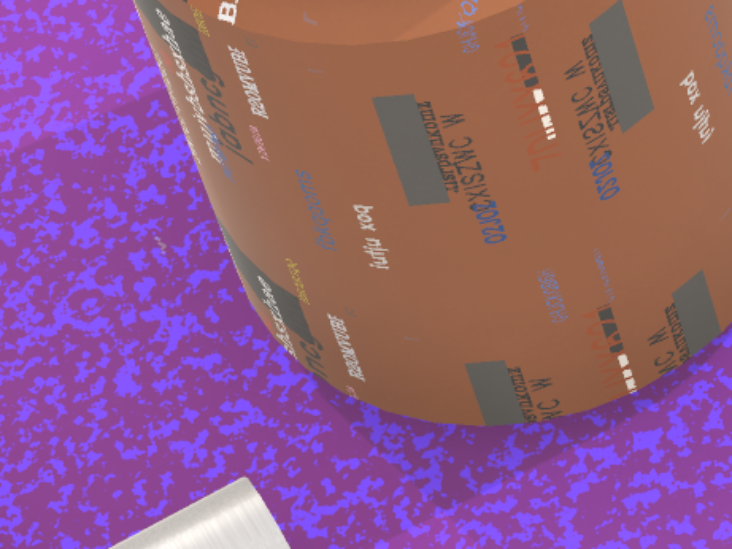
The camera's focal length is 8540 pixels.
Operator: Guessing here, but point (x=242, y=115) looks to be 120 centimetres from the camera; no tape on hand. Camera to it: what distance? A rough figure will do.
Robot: 118 centimetres.
